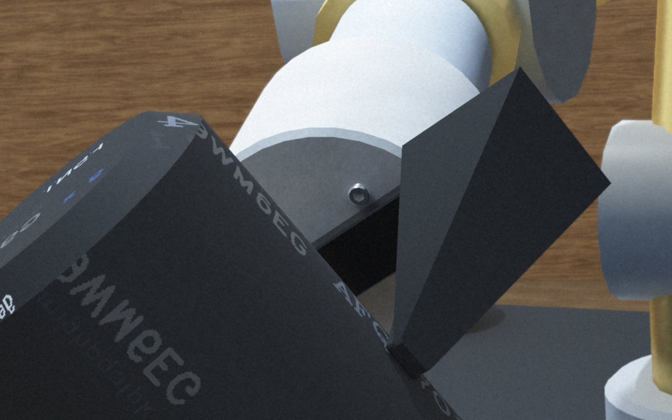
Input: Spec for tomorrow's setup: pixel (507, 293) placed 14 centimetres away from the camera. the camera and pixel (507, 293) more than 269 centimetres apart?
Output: yes
